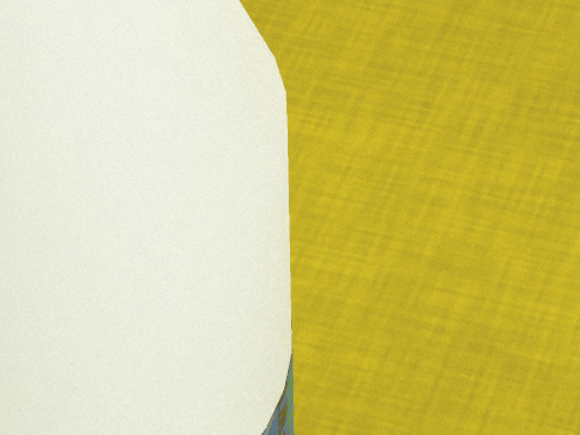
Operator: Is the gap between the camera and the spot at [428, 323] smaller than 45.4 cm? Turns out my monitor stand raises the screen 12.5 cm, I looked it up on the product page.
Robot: No.
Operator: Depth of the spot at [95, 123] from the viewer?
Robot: 30.4 cm.
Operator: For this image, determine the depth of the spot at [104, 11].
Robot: 30.2 cm.
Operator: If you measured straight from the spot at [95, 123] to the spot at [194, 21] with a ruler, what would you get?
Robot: 1.9 cm.
